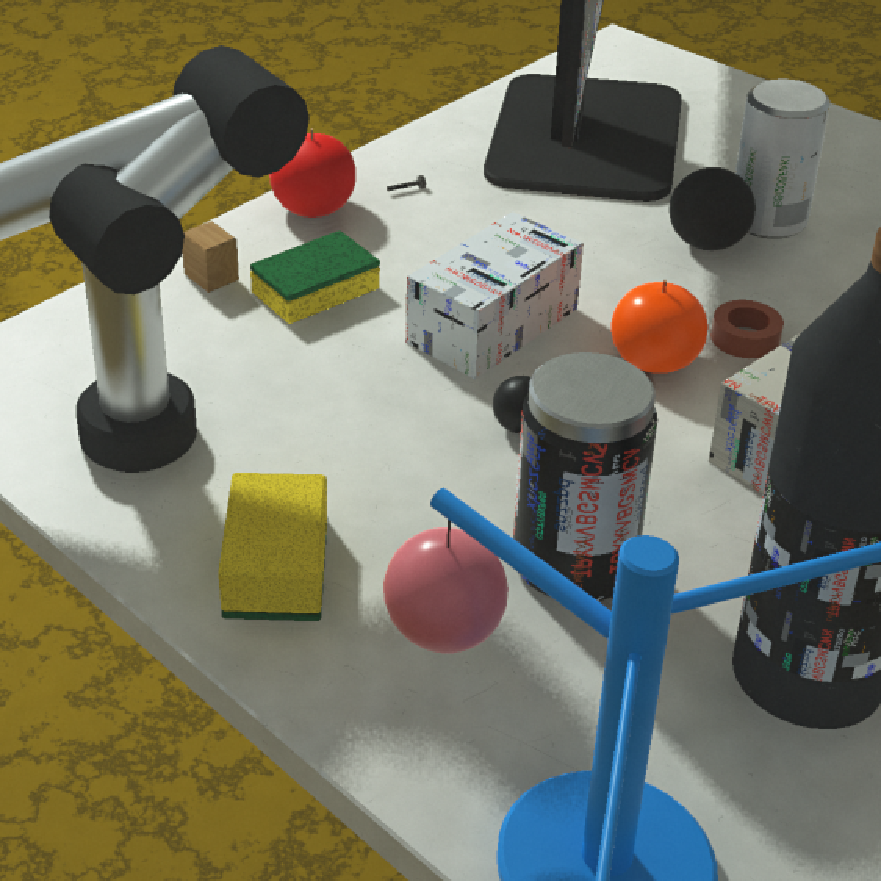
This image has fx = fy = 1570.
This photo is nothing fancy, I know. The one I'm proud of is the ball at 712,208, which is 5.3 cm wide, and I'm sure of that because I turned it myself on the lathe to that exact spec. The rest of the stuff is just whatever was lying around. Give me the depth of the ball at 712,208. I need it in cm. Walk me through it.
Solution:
Physical size: about 5.3 cm (your figure)
Opposite edges: (668, 208), (755, 208)
Size in pixels = 755 - 668 = 87 px
Distance from the camera = focal length * physical size / size in pixels = 1570 * 5.3 / 87 = 95.6 cm
